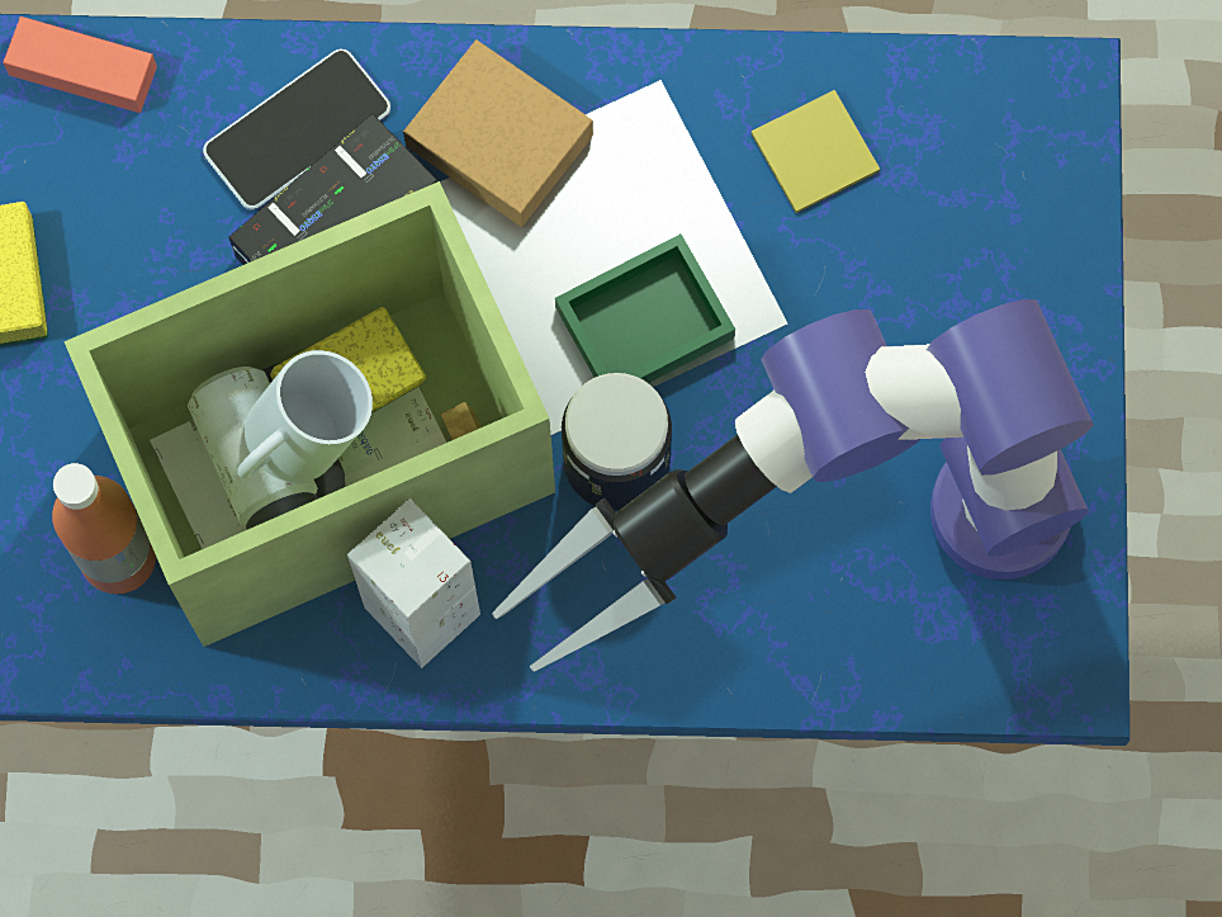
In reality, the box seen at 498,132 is 0.12m wide.
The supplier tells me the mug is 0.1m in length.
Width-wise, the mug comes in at 0.07m.
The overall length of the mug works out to 0.1m.
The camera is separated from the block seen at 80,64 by 2.78m.
